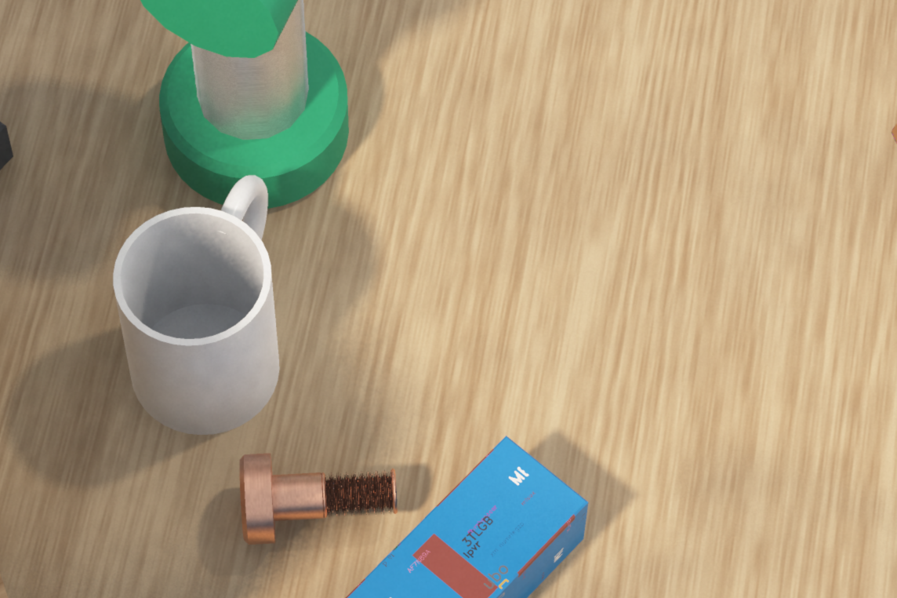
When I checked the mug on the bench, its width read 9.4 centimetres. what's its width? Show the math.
Real size = 9.4 cm (as stated)
So the width is 9.4 cm.
